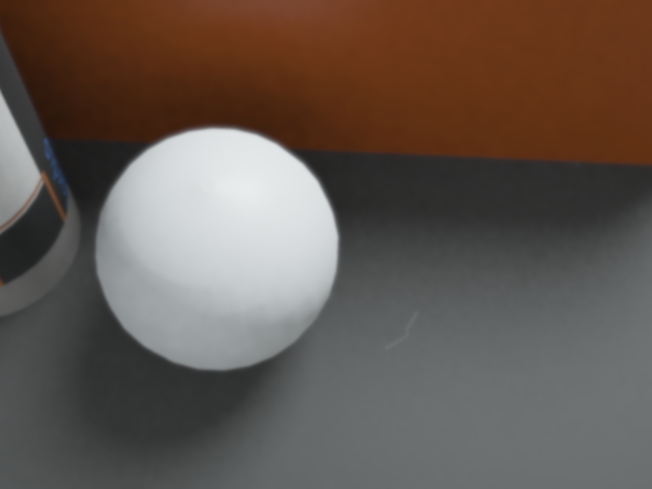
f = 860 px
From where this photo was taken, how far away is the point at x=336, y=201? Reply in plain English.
I'd estimate 24.6 centimeters.
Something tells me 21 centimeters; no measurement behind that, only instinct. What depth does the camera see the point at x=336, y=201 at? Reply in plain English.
About 24.6 centimeters from the camera.
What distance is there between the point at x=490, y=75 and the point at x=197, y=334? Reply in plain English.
About 10.1 centimeters apart.
